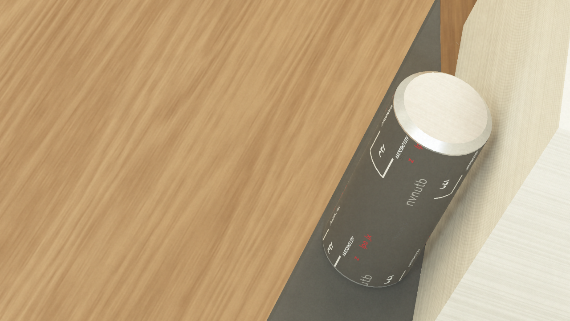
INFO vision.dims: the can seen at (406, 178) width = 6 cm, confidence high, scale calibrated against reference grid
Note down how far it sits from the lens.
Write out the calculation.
Actual size ≈ 6.0 cm (your figure)
Endpoints: (362, 154), (448, 205)
Size in the image = √((448 - 362)² + (205 - 154)²) = 100 px
Focal length ≈ 1950 px
Distance = focal length · actual size / size in the image = 1950 · 6.0 / 100 = 117.0 cm
